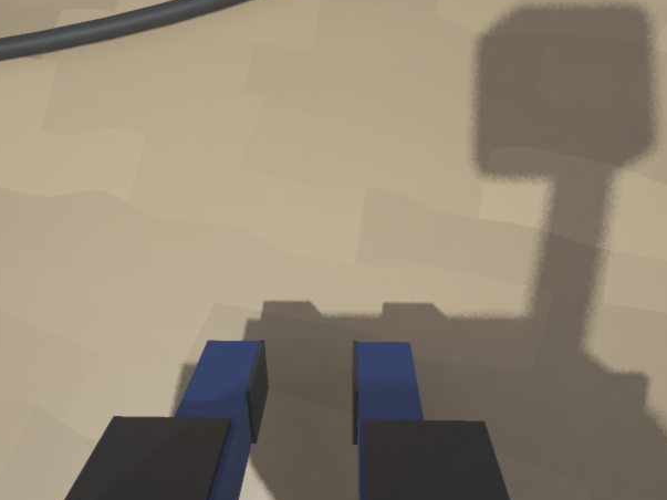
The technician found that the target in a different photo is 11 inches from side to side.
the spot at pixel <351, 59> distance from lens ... 6.6 inches
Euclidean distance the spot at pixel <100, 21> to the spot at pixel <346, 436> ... 6.1 inches
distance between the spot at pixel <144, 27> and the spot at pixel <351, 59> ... 2.8 inches
